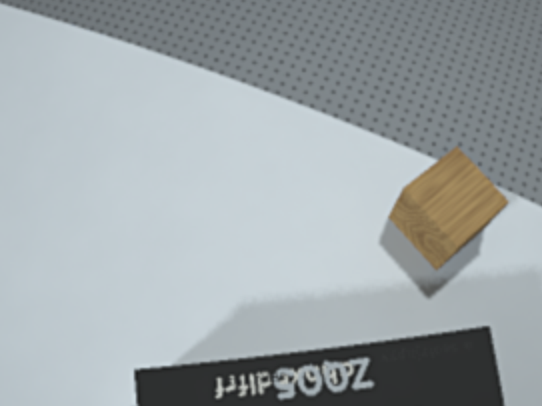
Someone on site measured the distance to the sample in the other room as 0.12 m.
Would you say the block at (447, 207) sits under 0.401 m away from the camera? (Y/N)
Y.
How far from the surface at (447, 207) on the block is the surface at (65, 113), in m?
0.221 m.
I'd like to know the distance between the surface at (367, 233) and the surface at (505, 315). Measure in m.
0.085 m.
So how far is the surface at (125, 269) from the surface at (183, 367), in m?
0.073 m.
